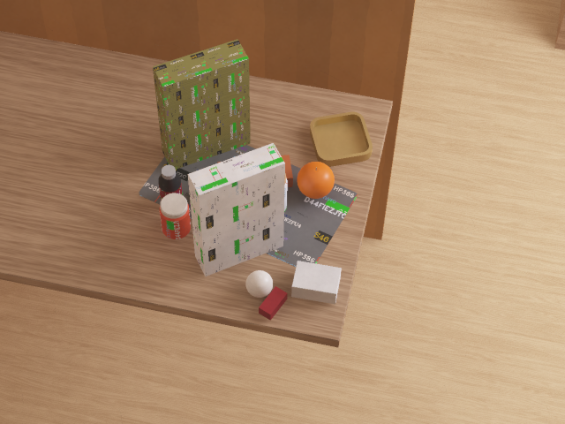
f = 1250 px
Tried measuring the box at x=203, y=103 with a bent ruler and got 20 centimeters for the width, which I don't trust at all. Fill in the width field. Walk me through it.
Distance from the camera ≈ 269.7 cm
Edges: (159, 119), (249, 90)
Size in the image = √((249 − 159)² + (119 − 90)²) = 95 px
True size = distance from the camera × size in the image / focal length = 269.7 × 95 / 1250 = 20.5 cm
